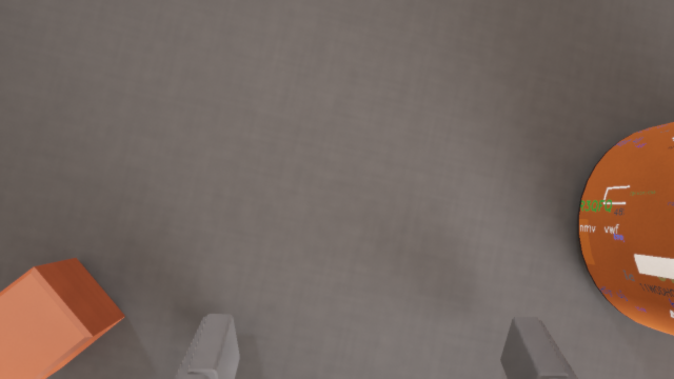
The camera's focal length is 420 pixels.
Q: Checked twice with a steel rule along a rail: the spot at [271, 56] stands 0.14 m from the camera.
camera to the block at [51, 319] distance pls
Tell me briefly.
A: That's 0.107 m.
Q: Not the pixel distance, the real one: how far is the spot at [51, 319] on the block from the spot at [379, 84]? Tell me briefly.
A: It comes to 0.116 m.
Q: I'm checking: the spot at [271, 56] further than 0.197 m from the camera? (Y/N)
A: N
